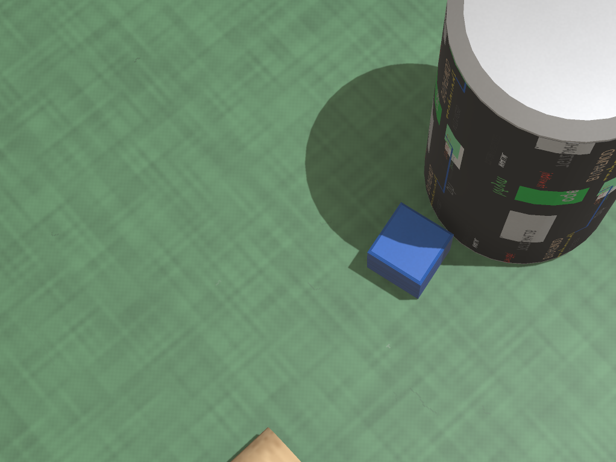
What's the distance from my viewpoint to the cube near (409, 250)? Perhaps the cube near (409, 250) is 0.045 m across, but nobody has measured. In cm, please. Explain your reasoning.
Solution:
Real size ≈ 2.2 cm
Edges: (380, 232), (437, 268)
Apparent size = √((437 - 380)² + (268 - 232)²) = 67 px
Focal length ≈ 1140 px
Distance from the camera = focal length · real size / apparent size = 1140 · 2.2 / 67 = 37.4 cm
